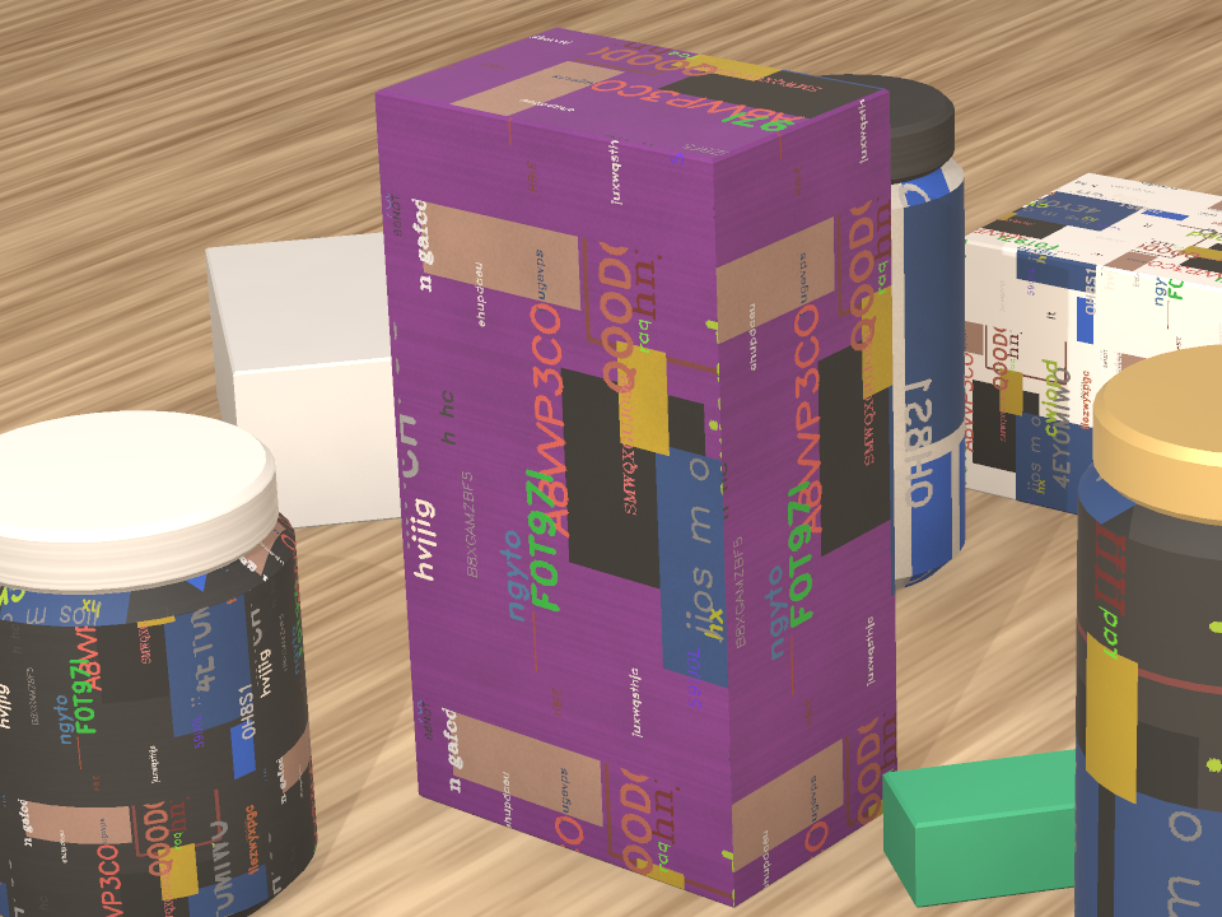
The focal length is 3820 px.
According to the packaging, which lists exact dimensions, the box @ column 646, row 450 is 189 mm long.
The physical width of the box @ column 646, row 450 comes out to 113 mm.
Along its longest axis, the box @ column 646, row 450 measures 189 mm.
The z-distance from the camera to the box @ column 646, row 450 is 828 mm.
